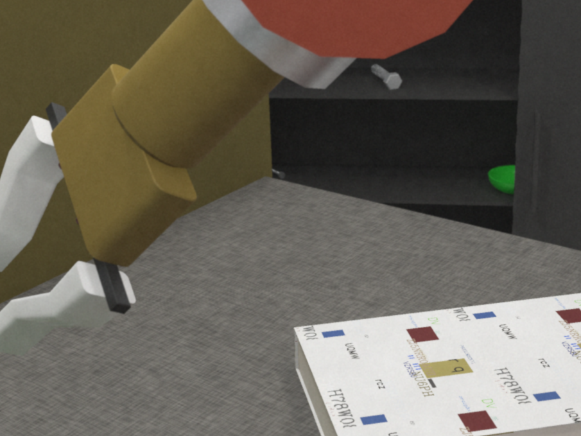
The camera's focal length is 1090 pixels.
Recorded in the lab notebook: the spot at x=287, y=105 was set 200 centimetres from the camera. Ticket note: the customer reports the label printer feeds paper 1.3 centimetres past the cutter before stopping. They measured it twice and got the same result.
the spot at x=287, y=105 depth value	200 centimetres
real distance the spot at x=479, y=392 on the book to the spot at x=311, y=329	14 centimetres
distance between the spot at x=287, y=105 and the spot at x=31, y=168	147 centimetres
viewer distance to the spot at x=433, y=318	82 centimetres
